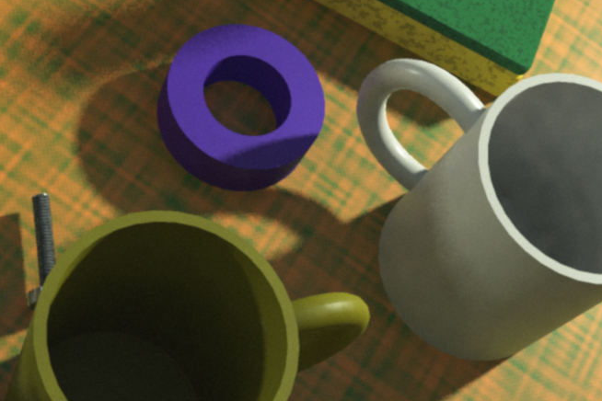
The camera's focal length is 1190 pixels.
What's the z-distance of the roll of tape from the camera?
about 0.431m

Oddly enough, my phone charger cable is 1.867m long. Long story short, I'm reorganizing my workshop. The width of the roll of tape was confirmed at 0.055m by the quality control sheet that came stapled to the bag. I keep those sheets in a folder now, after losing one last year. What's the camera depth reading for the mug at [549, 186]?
about 0.428m

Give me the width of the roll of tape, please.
0.055m

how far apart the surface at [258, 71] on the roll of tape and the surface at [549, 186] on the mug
about 0.112m

